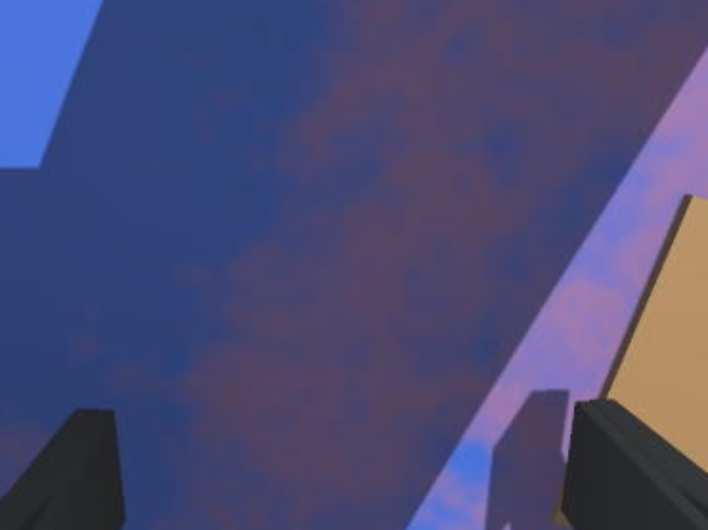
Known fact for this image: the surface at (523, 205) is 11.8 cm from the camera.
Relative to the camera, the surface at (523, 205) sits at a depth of 11.8 cm.
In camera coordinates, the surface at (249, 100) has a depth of 10.9 cm.
